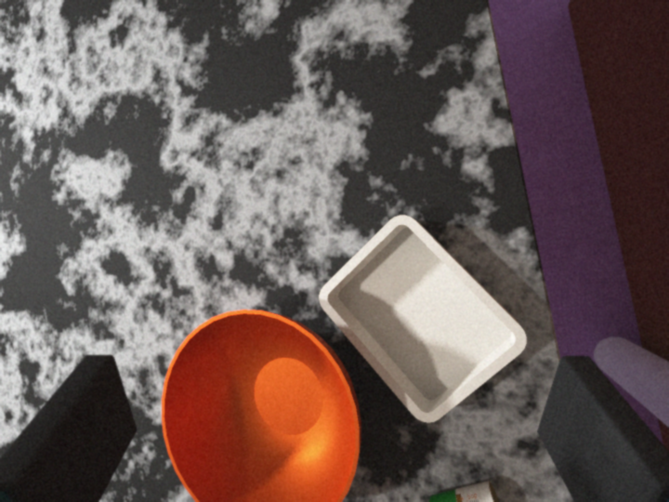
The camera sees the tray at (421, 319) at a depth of 338 mm.
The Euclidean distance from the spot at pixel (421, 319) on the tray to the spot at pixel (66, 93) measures 502 mm.
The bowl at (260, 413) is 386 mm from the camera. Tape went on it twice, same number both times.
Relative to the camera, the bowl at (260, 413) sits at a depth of 386 mm.
